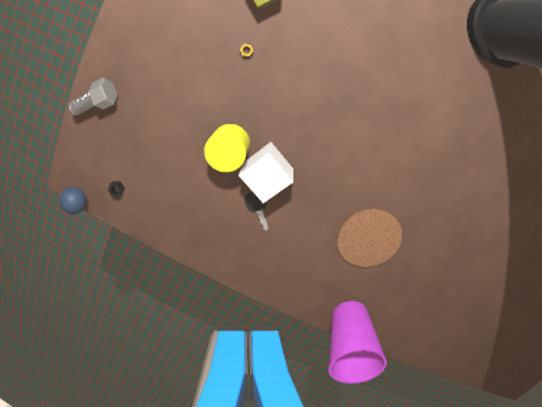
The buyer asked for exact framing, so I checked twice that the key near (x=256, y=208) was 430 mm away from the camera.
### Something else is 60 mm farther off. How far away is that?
490 mm

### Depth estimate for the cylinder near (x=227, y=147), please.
358 mm

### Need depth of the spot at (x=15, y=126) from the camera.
1281 mm

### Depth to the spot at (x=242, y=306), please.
1653 mm

